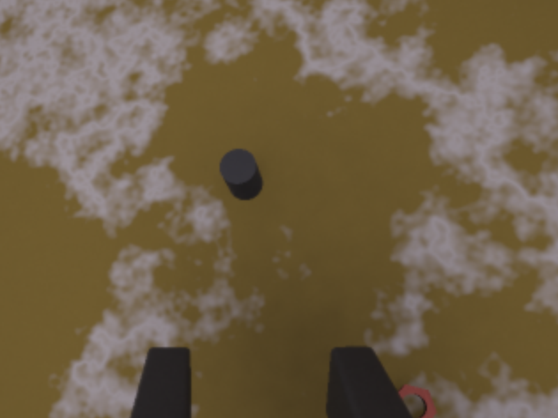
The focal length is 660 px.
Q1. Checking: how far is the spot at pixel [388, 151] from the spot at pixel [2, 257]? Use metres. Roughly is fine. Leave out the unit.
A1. 0.2

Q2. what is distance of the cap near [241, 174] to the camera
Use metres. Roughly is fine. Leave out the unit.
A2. 0.3

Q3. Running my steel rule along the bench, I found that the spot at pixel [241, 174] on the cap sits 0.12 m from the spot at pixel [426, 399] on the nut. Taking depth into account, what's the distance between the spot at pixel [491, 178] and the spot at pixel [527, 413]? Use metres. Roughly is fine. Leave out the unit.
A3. 0.1

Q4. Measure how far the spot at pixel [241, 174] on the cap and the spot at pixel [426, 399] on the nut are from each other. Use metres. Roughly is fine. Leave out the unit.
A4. 0.12

